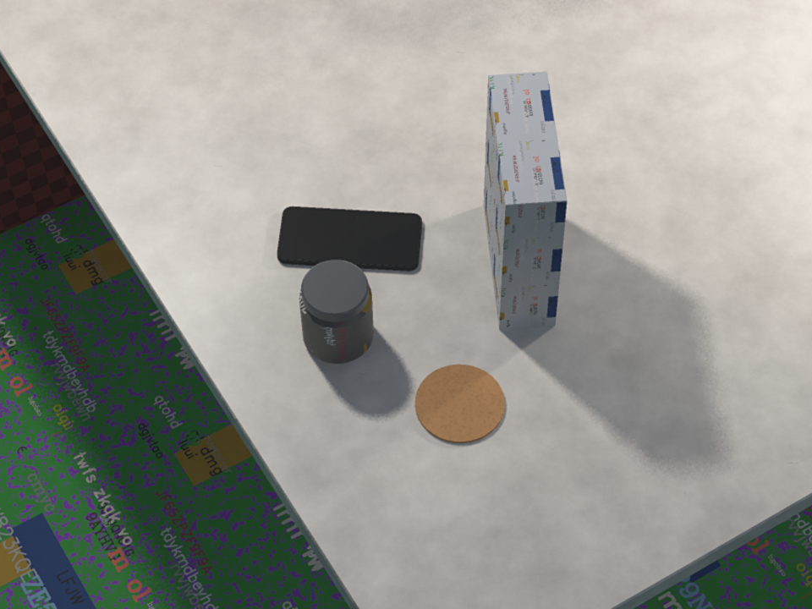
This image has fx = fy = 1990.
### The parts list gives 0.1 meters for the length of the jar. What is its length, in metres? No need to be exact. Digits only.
0.1

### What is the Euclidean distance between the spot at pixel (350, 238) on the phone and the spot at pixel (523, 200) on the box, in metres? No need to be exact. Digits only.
0.3

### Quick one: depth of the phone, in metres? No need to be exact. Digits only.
2

